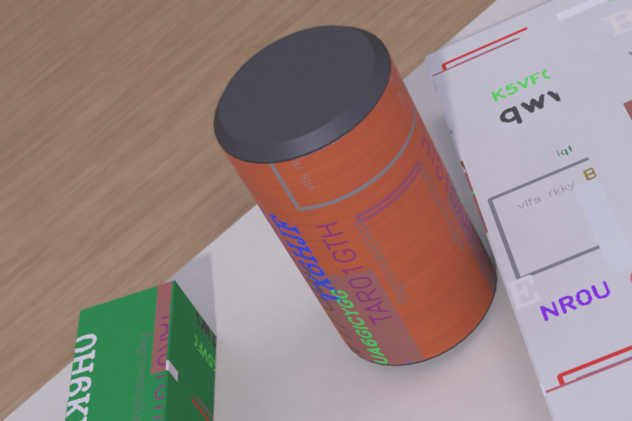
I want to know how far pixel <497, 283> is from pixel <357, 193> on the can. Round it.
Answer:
My estimate is 10 centimeters.
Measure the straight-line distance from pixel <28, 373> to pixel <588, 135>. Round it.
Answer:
Close to 151 centimeters.
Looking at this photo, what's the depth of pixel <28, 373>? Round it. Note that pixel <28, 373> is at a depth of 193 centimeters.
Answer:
That's 193 centimeters.
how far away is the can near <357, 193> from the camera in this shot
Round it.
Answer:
46 centimeters from the camera.
